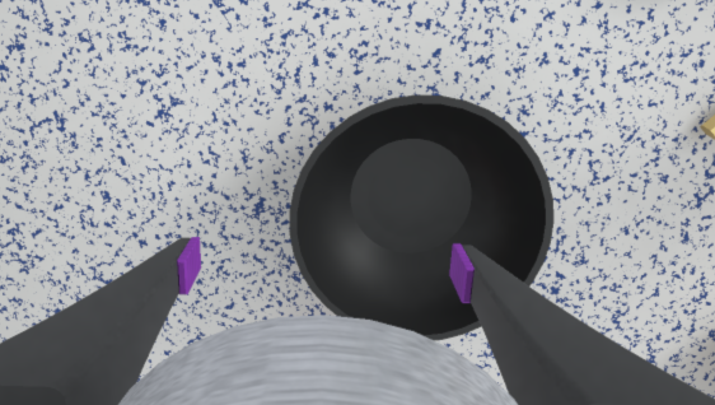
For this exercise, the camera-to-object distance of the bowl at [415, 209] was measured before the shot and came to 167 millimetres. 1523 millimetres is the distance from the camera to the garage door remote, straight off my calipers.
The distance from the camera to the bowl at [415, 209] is 167 millimetres.
